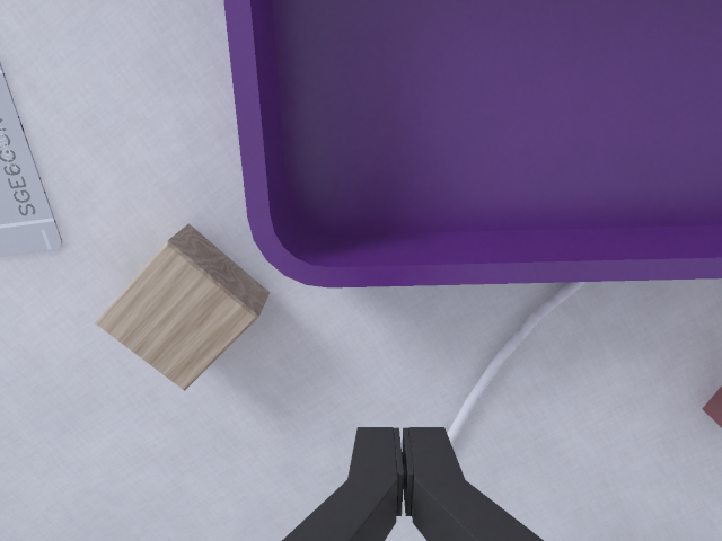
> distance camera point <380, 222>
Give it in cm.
19.6
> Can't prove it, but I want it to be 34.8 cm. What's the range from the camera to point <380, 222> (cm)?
19.6
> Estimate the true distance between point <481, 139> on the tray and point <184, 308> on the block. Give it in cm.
12.4
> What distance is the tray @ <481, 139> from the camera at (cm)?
18.5
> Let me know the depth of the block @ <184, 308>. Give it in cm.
18.6
